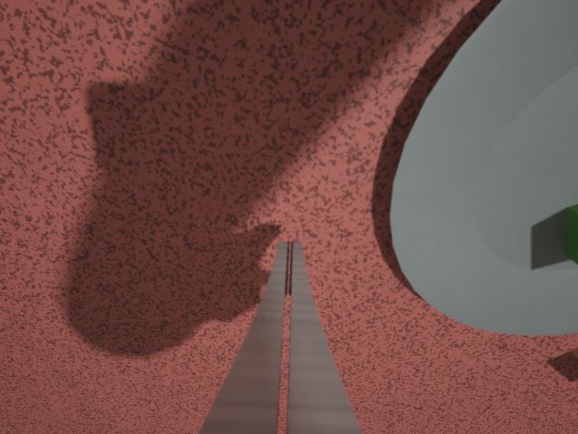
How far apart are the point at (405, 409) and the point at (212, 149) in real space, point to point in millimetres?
Approx. 276 mm
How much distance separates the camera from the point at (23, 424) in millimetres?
Approx. 291 mm
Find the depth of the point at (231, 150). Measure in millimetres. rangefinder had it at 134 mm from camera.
134 mm
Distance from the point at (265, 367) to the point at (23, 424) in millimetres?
Approx. 395 mm
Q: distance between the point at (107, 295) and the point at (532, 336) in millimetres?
Approx. 296 mm
